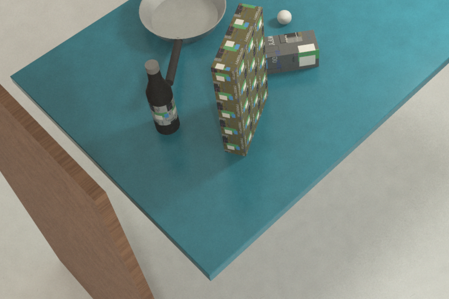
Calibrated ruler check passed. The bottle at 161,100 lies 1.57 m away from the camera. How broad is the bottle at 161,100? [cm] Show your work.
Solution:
Depth ≈ 157.0 cm (as stated)
Endpoints: (147, 100), (172, 93)
Span in pixels = √((172 − 147)² + (100 − 93)²) = 26 px
Focal length ≈ 680 px
Real span = depth × span in pixels / focal length = 157.0 × 26 / 680 = 6.0 cm
